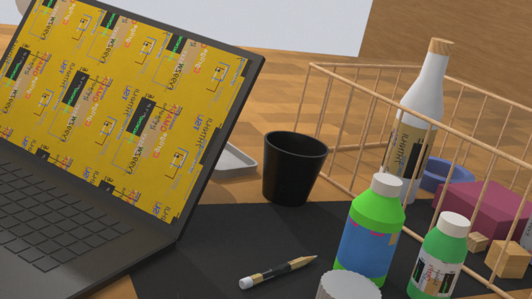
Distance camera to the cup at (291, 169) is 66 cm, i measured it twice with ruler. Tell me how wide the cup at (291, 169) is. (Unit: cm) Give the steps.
Distance = 66.0 cm (your figure)
Edge pixels: (263, 166), (319, 171)
Span in pixels = √((319 - 263)² + (171 - 166)²) = 56 px
Focal length ≈ 580 px
Physical span = distance × span in pixels / focal length = 66.0 × 56 / 580 = 6.4 cm
